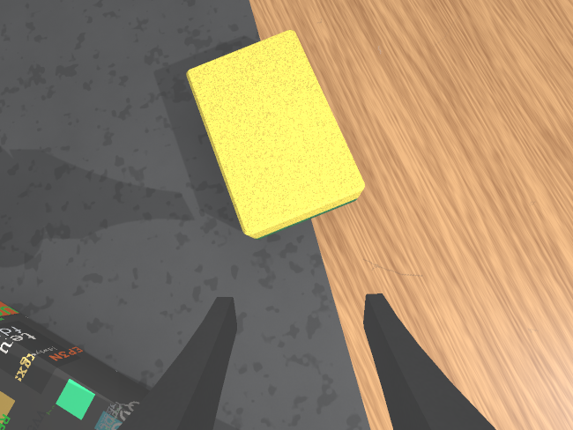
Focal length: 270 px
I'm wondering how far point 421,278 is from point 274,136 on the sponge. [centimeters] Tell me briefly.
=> Somewhere around 12.5 centimetres.
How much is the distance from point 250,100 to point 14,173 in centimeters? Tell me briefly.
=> I get 18.4 centimetres.
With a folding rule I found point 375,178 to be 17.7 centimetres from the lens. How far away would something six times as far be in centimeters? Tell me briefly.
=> Going by the figure you gave, it's 106.2 centimetres.
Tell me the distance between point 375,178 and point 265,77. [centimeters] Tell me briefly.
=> It comes to 9.3 centimetres.
